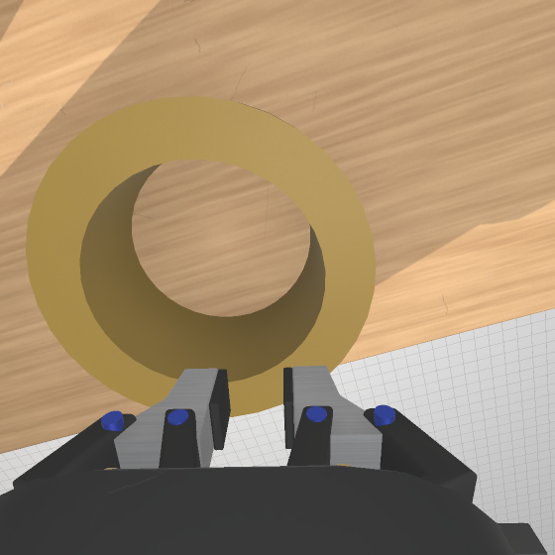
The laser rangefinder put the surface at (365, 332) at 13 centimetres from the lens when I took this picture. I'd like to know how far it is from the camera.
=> 13 centimetres
